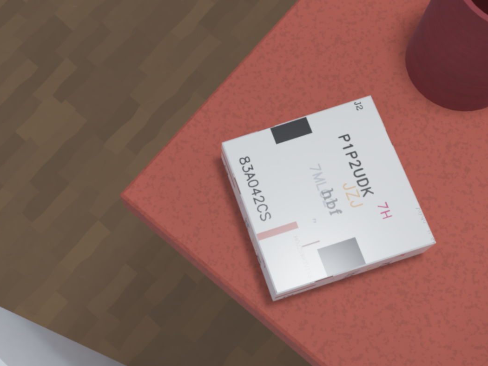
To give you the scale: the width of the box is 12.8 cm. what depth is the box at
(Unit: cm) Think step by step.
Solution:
True size ≈ 12.8 cm (given)
Edge pixels: (245, 223), (403, 170)
Size in pixels = sqrt((403 - 245)^2 + (223 - 170)^2) = 167 px
Focal length ≈ 720 px
Distance = focal length * true size / size in pixels = 720 * 12.8 / 167 = 55.2 cm
